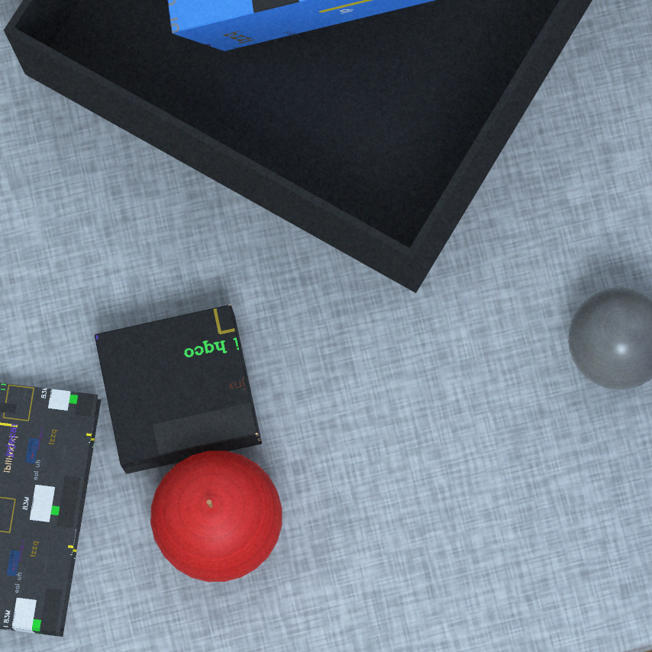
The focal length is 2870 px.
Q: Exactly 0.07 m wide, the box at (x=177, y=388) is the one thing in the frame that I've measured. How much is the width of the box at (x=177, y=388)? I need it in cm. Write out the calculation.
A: Actual size ~ 7.0 cm (your figure)
There's nothing to calculate: the width is 7.0 cm.
